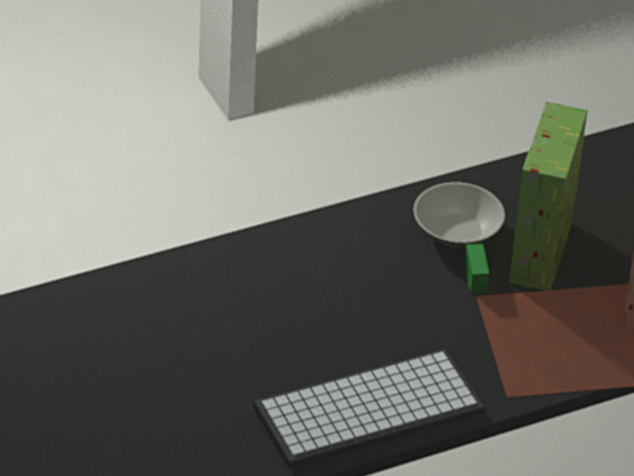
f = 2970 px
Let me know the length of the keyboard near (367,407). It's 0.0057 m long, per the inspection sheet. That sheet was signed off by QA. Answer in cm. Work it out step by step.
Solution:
0.0057 m can't be right, so I'll go by the picture.
Depth ≈ 417.8 cm
Edges: (270, 434), (465, 380)
Apparent size = √((465 - 270)² + (434 - 380)²) = 202 px
Physical size = depth × apparent size / focal length = 417.8 × 202 / 2970 = 28.4 cm
